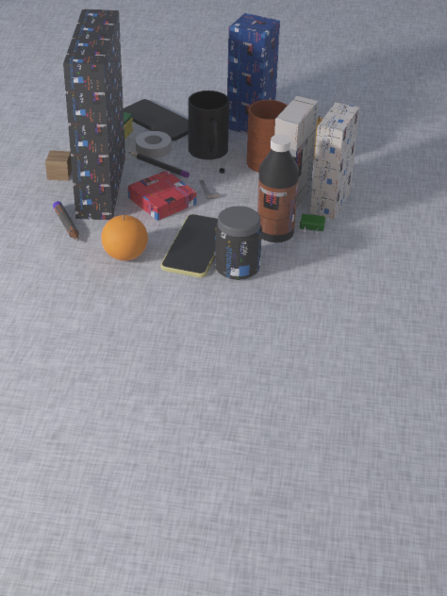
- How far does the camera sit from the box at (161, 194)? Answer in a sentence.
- In camera coordinates, the box at (161, 194) has a depth of 169 cm.
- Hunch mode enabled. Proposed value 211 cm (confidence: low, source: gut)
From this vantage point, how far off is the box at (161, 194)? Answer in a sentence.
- The depth at the box at (161, 194) is 169 cm.
